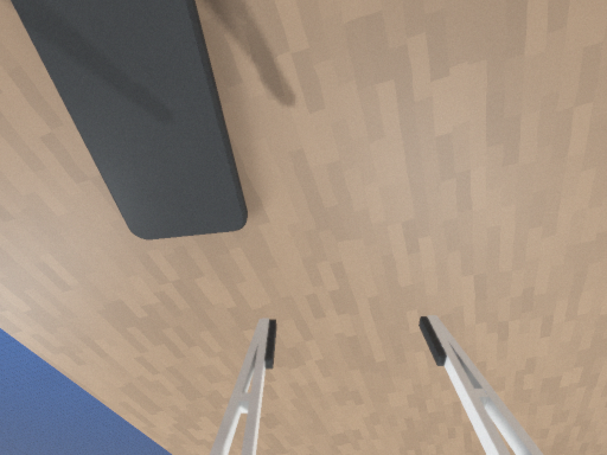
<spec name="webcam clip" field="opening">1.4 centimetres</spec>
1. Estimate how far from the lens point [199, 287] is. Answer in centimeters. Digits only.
23.4
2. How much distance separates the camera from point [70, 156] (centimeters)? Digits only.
17.6
